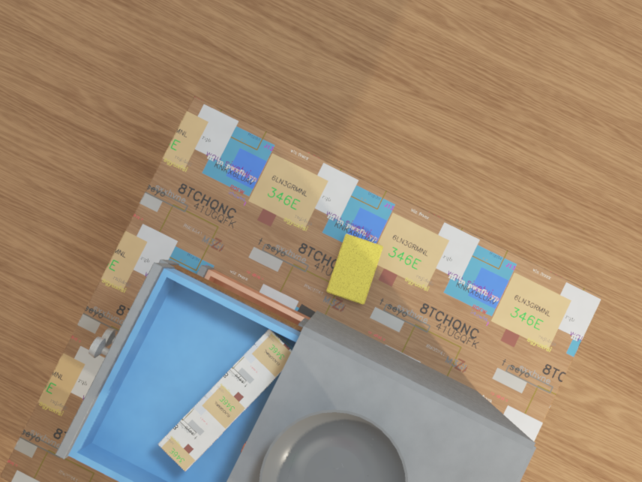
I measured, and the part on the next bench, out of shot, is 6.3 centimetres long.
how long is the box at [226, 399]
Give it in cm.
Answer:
Looks like 20.3 centimetres.
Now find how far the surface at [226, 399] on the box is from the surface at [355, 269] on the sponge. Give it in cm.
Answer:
approx 46.5 centimetres
